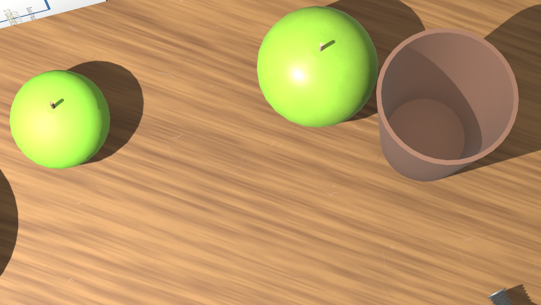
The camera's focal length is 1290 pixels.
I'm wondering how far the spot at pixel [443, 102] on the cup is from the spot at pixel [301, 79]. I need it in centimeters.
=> 12
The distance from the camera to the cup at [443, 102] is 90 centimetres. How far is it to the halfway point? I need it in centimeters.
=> 45
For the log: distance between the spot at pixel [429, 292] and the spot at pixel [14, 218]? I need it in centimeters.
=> 29
